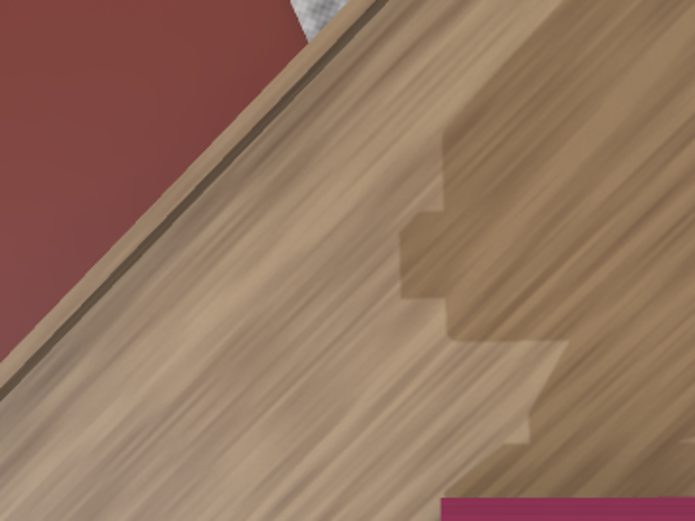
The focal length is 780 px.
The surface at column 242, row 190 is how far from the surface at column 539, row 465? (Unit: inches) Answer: about 3.3 inches
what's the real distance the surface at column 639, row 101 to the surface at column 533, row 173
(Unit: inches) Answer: about 1 inch
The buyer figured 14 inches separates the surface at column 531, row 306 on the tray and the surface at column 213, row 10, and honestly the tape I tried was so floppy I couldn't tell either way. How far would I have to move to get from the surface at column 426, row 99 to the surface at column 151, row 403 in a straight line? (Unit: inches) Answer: about 3.3 inches
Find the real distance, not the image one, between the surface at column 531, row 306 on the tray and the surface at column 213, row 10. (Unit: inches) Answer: about 3.5 inches
